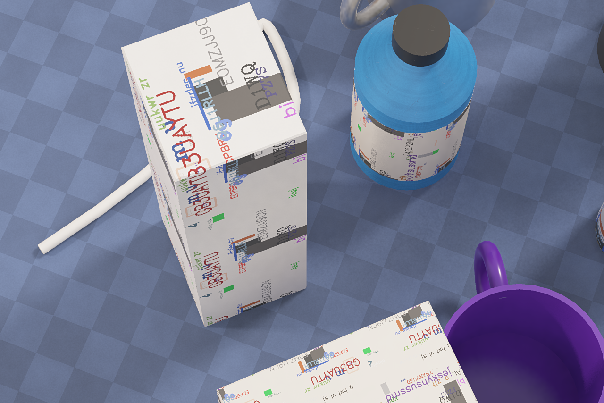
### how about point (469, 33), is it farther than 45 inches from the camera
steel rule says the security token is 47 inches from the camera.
No.

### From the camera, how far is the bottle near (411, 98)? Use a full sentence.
Along the camera's viewing axis, the bottle near (411, 98) is 33 inches out.

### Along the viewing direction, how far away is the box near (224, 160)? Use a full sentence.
The box near (224, 160) sits 28 inches from the camera.

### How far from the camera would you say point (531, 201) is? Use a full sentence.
The camera depth at point (531, 201) is 37 inches.

